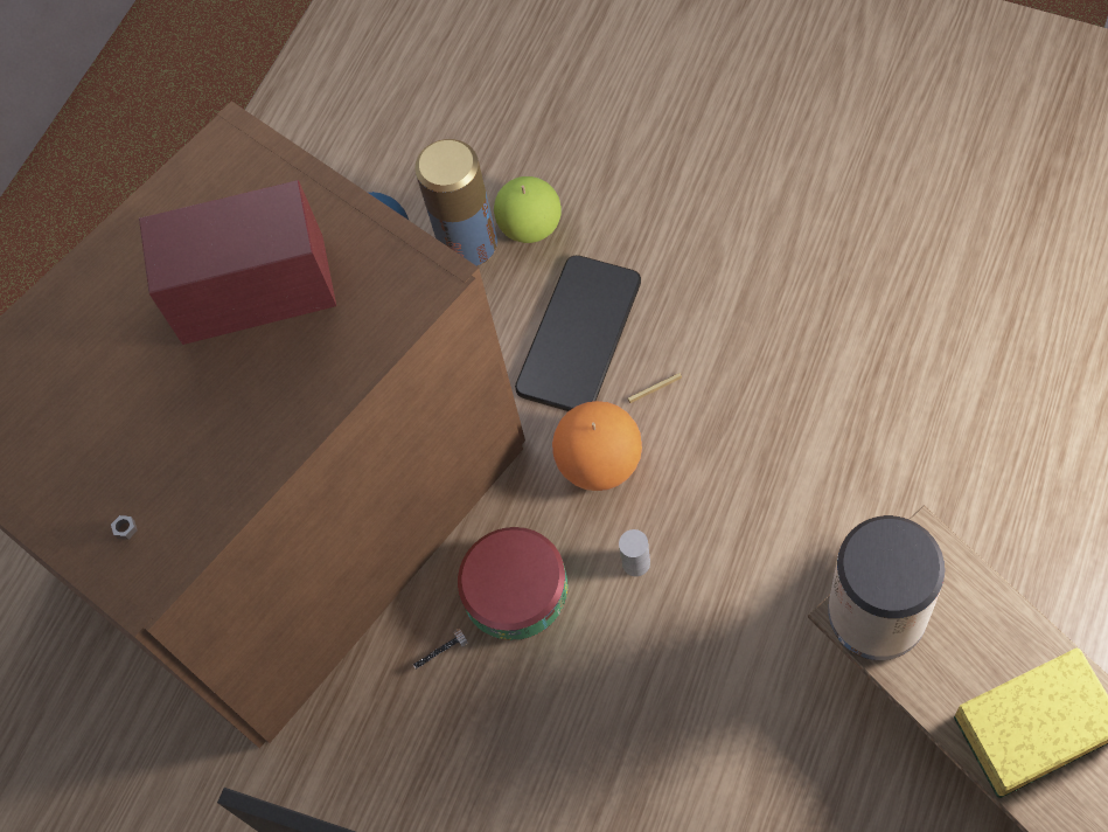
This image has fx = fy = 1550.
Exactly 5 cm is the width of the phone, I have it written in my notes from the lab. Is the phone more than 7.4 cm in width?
no
